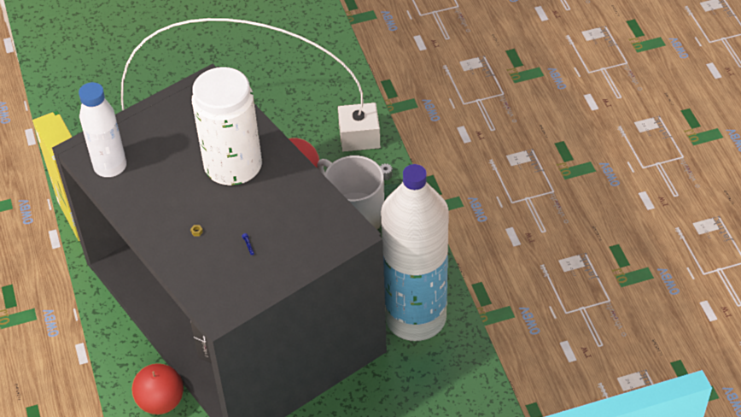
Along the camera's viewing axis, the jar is 1.81m out.
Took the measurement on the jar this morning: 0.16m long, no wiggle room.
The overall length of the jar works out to 0.16m.
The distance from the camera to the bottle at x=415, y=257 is 1.94m.
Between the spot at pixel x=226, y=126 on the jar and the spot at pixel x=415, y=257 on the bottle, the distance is 0.31m.
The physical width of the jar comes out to 0.07m.
